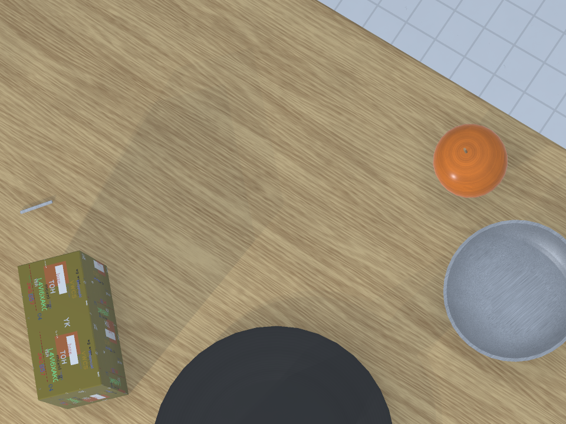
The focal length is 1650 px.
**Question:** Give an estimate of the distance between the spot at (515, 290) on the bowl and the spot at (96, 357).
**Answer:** around 1.3 feet

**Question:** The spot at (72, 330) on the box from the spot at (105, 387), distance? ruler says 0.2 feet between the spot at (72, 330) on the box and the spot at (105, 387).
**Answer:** 0.2 feet

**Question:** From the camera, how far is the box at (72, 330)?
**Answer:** around 5 feet

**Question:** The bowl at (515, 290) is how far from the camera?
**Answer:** around 5 feet

